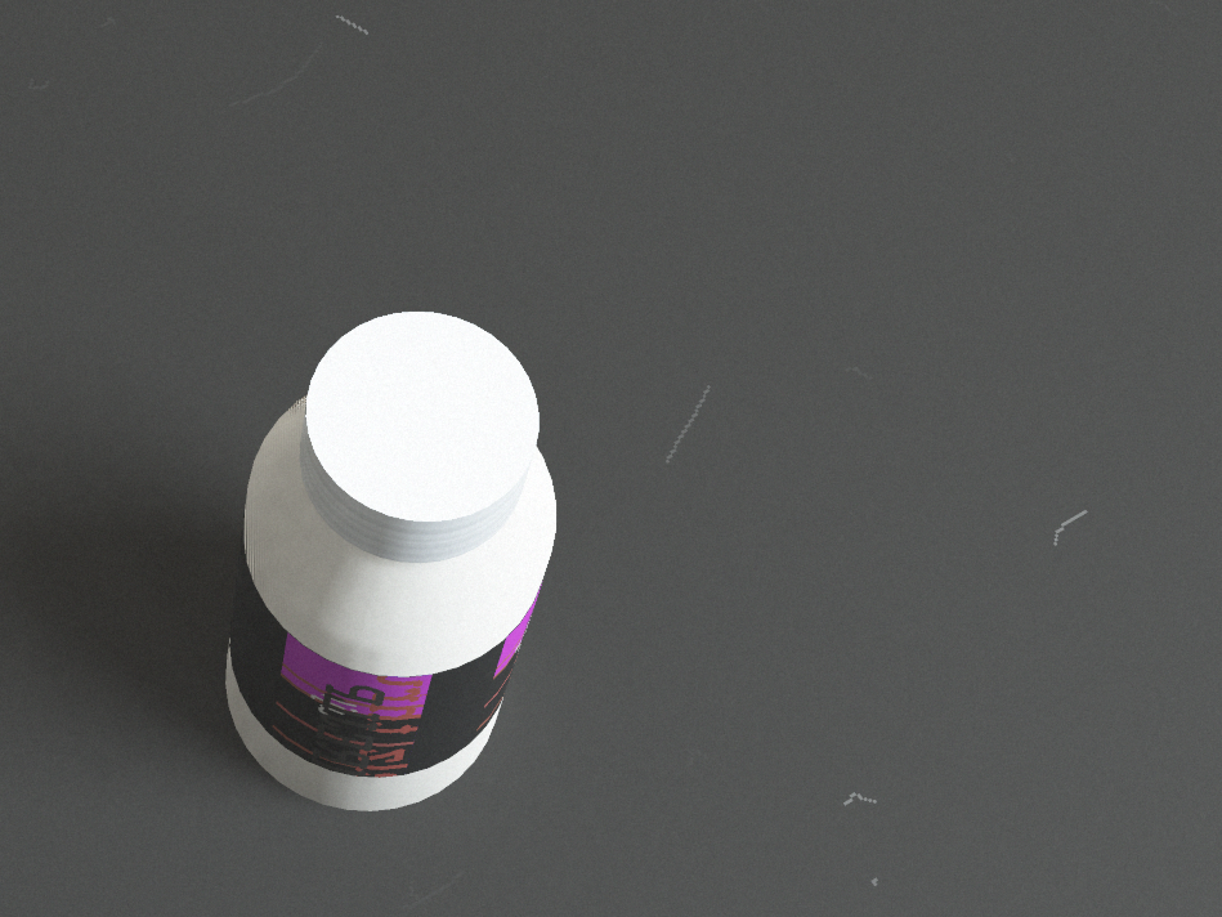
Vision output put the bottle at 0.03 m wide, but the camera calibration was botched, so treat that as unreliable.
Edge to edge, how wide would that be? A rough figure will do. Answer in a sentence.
It's about 0.04 m across.
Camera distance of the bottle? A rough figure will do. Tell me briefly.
0.43 m, roughly.
